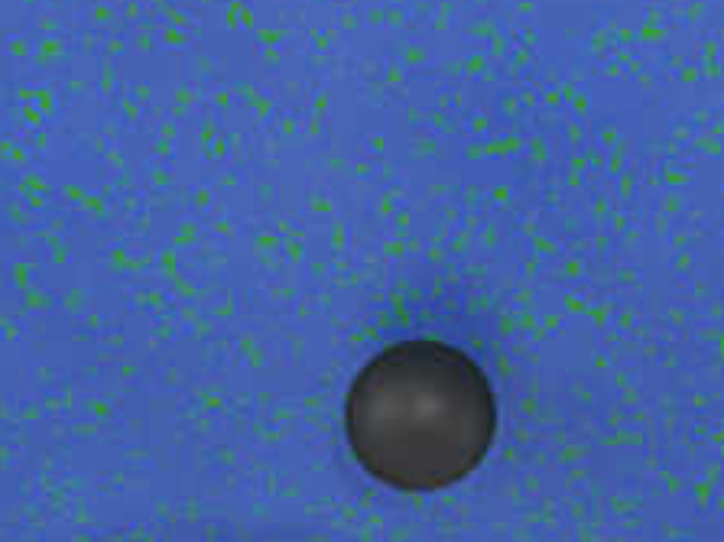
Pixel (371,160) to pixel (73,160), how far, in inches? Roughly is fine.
3 in

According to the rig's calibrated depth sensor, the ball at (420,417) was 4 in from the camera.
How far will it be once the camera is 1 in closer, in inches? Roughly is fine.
3 in

